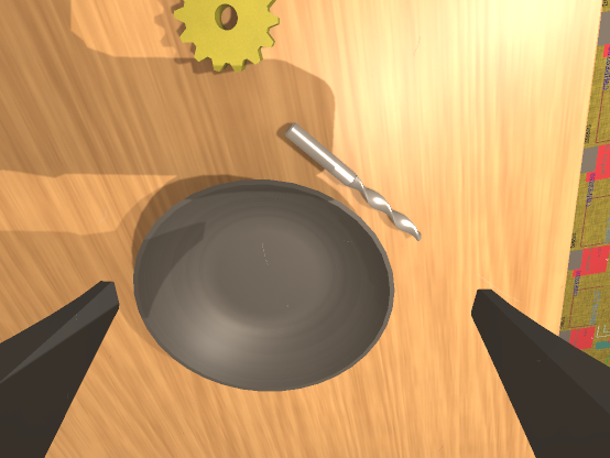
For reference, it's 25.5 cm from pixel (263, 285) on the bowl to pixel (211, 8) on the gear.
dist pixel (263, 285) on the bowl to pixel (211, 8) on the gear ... 25.5 cm
